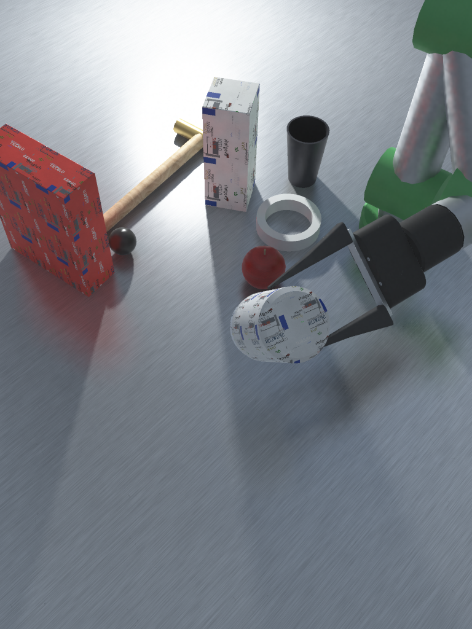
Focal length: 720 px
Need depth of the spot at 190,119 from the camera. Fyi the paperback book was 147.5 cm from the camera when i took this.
The spot at 190,119 sits about 130.5 cm away.

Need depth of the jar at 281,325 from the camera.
That's 79 cm.

